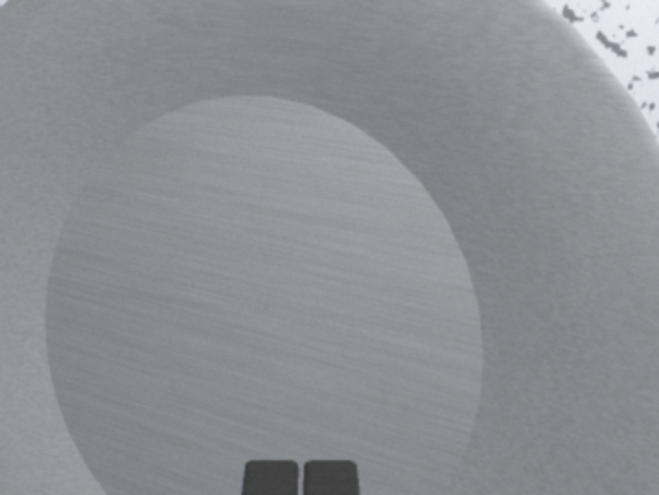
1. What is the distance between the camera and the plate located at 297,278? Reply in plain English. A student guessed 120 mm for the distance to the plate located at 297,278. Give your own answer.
Depth: 193 mm.
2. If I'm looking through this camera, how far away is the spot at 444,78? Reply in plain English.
167 mm from the camera.
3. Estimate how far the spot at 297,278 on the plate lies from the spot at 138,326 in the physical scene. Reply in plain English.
About 52 mm.
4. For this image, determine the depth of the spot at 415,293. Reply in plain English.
The spot at 415,293 sits about 183 mm away.
